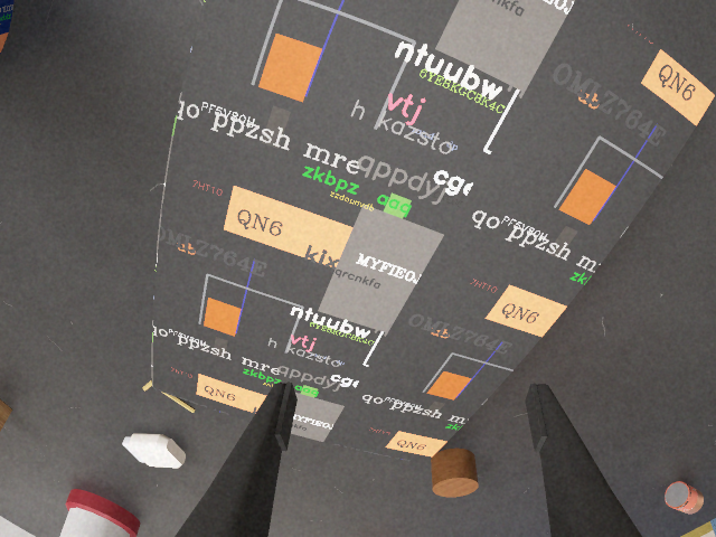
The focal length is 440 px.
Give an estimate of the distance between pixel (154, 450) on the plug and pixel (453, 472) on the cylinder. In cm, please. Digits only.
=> 19.5
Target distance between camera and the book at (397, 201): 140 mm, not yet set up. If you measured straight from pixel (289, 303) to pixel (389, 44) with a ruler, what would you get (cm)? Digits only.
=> 10.1
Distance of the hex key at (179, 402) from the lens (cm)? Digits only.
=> 24
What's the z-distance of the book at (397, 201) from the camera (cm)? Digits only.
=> 14.1
